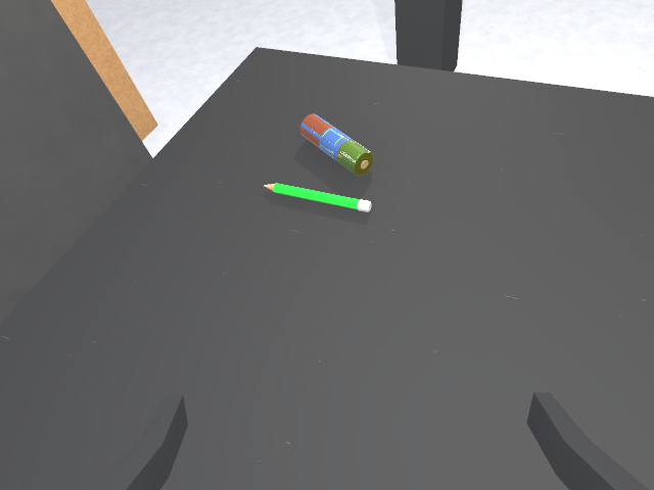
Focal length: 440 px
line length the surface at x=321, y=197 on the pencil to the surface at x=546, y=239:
16 cm.
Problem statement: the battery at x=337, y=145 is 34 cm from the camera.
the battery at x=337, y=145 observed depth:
34 cm.
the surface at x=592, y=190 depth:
30 cm.
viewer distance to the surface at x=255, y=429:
24 cm.
